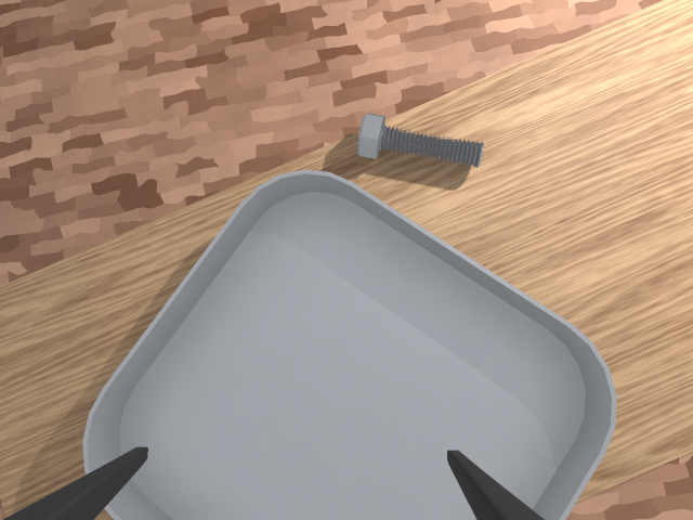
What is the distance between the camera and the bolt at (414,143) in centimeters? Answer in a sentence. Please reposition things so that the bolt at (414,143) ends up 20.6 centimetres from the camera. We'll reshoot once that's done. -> That's 36.5 centimetres.
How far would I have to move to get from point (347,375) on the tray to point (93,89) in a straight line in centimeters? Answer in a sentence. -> I'd say 32.5 centimetres.
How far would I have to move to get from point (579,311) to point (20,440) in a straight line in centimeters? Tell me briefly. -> Looks like 43 centimetres.
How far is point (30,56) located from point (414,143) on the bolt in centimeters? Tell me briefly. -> About 35 centimetres, straight-line.
